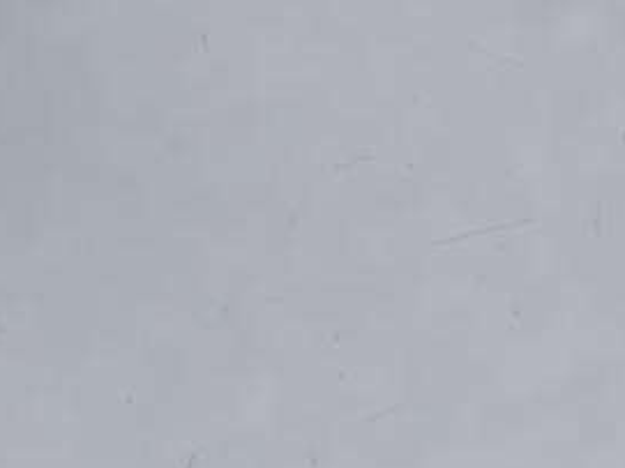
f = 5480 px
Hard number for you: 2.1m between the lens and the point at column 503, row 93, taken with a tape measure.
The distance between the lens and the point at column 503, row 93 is 2.1m.
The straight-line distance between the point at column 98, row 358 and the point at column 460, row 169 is 0.16m.
